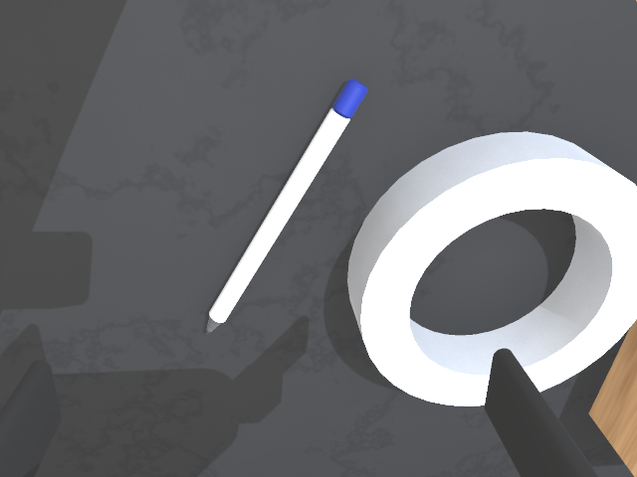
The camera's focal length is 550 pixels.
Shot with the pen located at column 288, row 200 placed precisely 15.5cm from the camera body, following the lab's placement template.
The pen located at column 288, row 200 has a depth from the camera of 15.5cm.
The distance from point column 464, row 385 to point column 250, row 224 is 9cm.
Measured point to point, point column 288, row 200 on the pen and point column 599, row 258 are 9.9cm apart.
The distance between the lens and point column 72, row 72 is 13.3cm.
